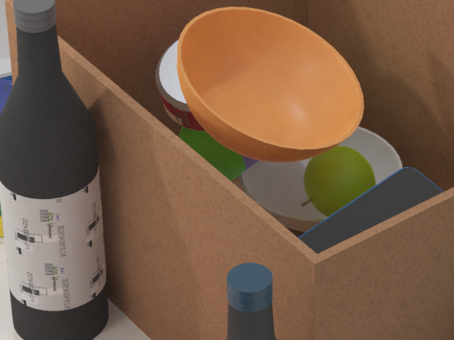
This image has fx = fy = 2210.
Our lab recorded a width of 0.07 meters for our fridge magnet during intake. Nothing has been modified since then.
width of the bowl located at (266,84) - 0.15 meters
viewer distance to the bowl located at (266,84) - 1.77 meters
